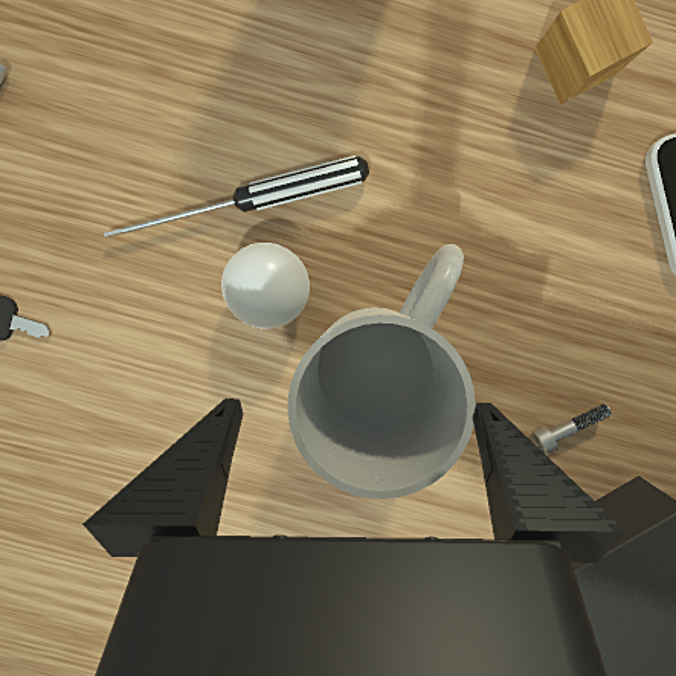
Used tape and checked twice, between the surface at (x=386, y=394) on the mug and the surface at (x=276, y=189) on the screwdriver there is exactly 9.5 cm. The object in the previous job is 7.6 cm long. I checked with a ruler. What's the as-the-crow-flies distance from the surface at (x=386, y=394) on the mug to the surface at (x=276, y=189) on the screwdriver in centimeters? 9.5 cm.
